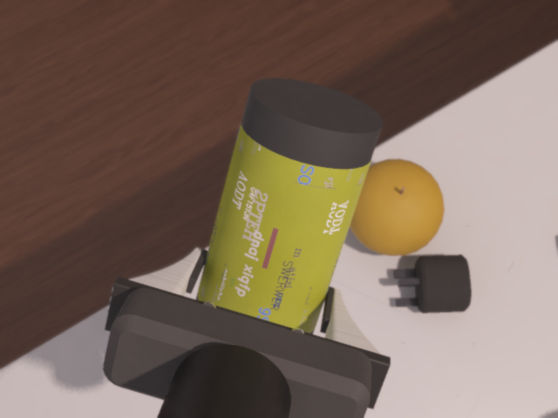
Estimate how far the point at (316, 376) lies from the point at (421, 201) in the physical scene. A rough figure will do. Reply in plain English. Around 33 cm.
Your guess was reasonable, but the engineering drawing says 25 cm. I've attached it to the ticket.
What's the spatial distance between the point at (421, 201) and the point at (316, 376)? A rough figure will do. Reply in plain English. That's given as 25 cm.
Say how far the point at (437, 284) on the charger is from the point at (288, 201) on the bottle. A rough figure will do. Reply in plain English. 23 cm
